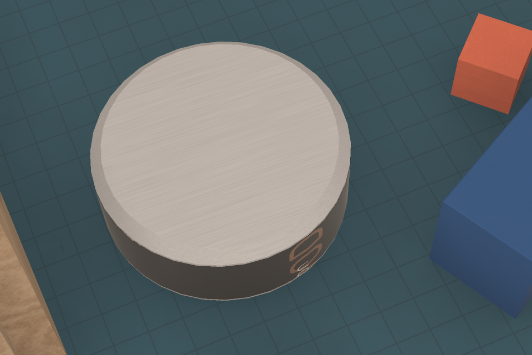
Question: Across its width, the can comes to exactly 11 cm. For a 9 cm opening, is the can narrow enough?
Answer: no

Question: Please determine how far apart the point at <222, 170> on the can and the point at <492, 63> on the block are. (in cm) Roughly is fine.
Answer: 14 cm

